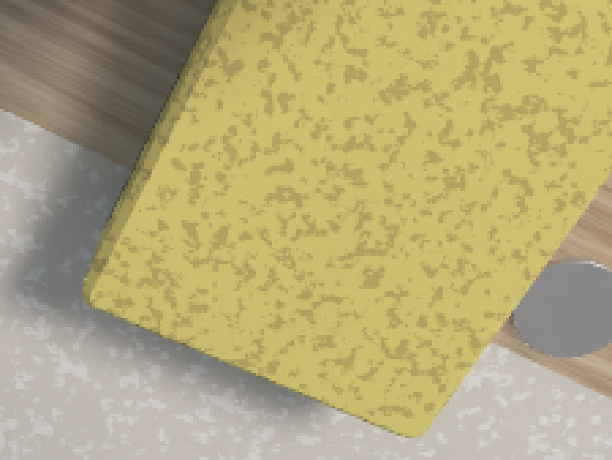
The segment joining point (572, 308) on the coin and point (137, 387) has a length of 99 millimetres.
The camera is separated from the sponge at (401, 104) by 188 millimetres.
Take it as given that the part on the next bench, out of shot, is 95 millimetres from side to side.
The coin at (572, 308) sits 241 millimetres from the camera.
